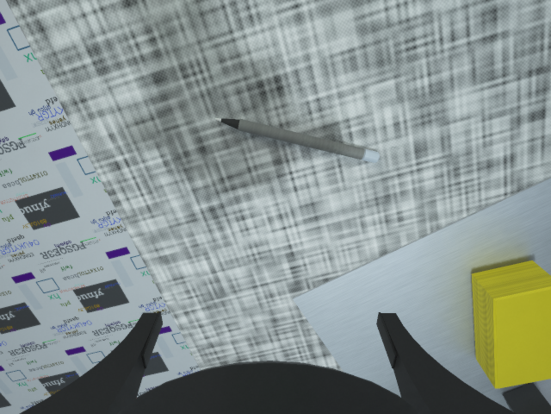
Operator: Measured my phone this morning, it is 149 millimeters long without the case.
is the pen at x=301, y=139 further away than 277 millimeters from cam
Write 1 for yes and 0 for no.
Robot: 0
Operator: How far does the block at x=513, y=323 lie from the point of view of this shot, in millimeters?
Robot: approx. 263 millimeters
